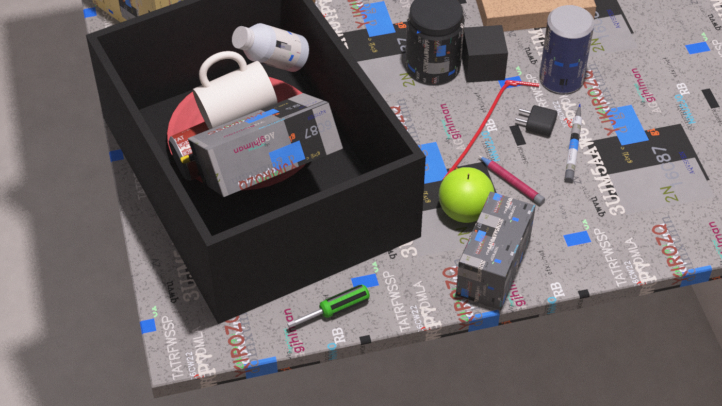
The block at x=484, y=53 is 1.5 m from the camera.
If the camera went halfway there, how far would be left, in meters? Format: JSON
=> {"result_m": 0.75}
